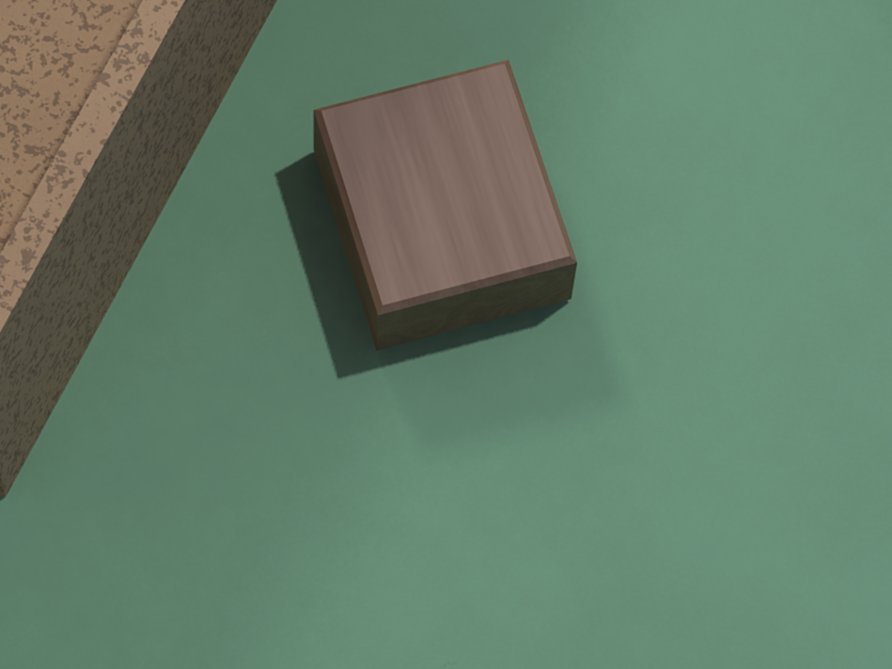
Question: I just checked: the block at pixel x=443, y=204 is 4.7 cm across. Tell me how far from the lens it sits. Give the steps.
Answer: Physical size ≈ 4.7 cm, as given
Endpoints: (340, 236), (546, 171)
Size in the image = √((546 − 340)² + (236 − 171)²) = 216 px
Focal length ≈ 3900 px
Depth = focal length × physical size / size in the image = 3900 × 4.7 / 216 = 84.9 cm
